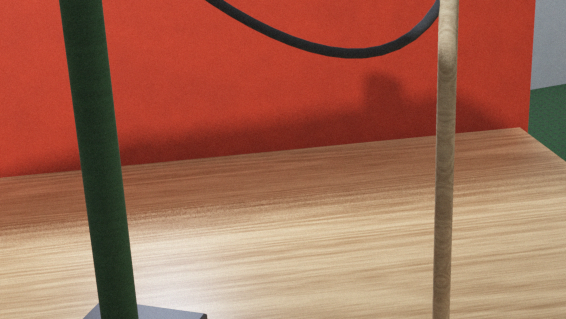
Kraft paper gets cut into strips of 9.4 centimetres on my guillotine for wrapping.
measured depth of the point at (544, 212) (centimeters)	95.4
